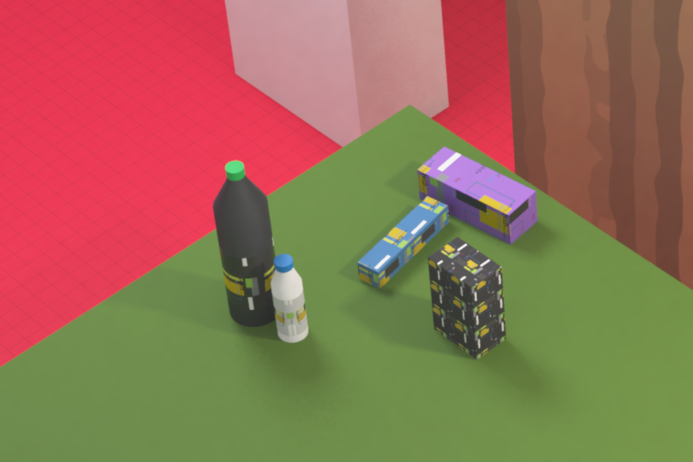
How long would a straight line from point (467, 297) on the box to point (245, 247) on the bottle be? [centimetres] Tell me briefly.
Around 36 cm, point to point.

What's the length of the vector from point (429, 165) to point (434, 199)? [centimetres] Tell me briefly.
Approximately 6 cm.

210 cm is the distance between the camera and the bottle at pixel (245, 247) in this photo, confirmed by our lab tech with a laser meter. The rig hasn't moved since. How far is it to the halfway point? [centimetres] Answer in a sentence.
Going by the figure you gave, it's 105 cm.

